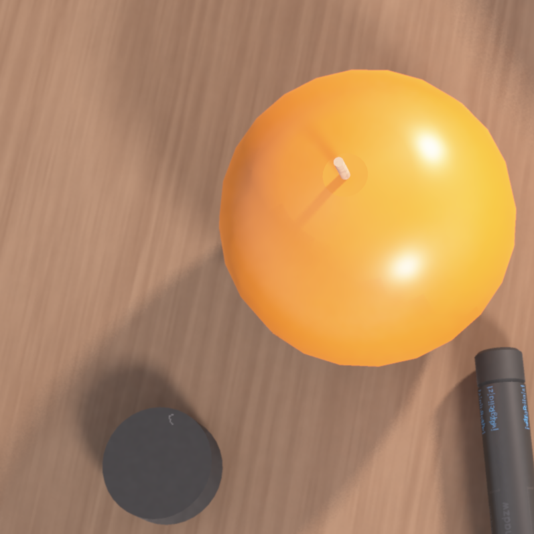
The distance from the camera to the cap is 47.2cm.
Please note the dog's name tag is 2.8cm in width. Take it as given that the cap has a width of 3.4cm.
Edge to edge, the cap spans 3.4cm.
